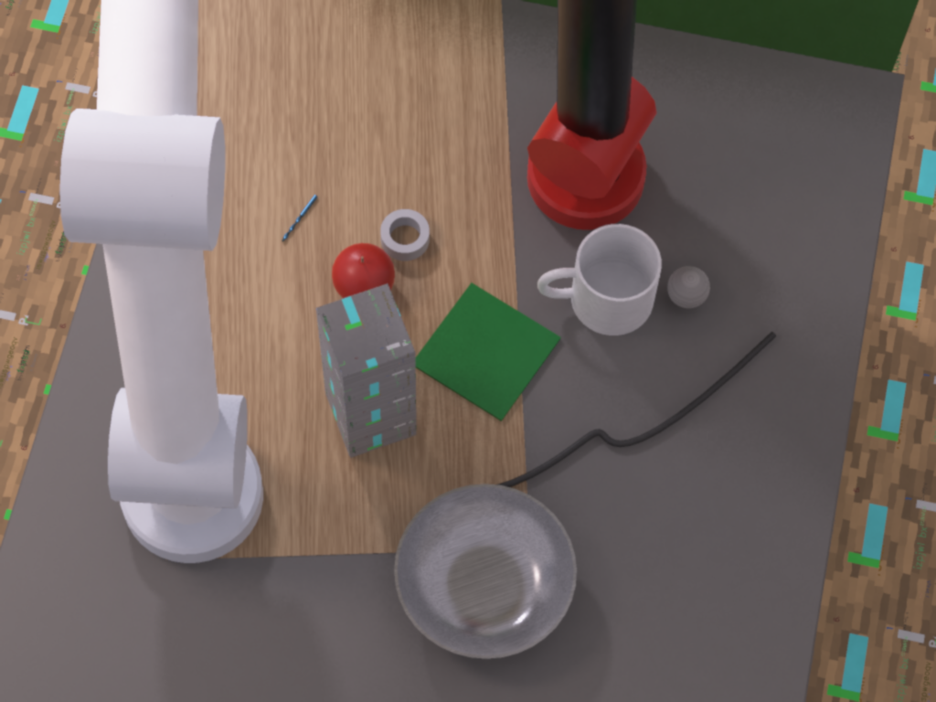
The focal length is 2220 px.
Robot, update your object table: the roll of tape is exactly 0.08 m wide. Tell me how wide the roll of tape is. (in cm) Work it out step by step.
Actual span = 8.0 cm (your figure)
Answer: 8.0 cm
